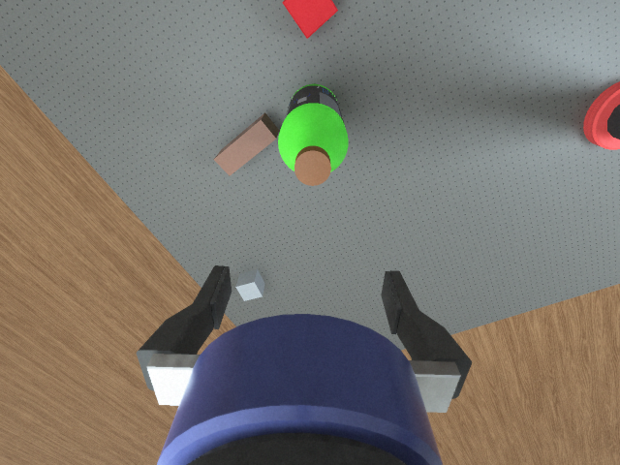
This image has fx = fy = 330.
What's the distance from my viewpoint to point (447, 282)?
0.611 metres
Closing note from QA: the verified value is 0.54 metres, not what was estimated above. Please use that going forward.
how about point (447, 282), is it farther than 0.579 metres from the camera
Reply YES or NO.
NO
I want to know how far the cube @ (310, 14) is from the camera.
0.316 metres
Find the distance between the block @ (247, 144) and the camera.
0.385 metres
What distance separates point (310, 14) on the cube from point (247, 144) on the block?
0.148 metres
